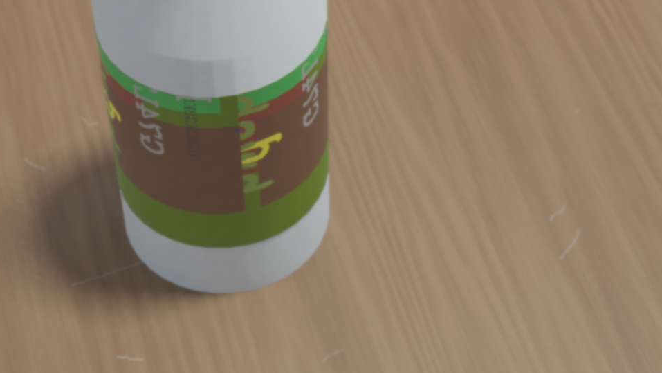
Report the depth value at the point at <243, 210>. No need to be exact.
13 inches
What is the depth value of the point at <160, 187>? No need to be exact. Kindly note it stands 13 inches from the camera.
13 inches
